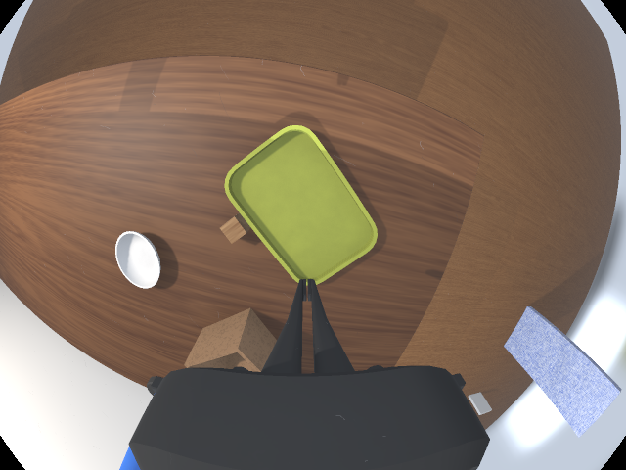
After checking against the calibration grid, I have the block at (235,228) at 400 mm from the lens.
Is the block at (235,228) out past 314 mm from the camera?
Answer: yes
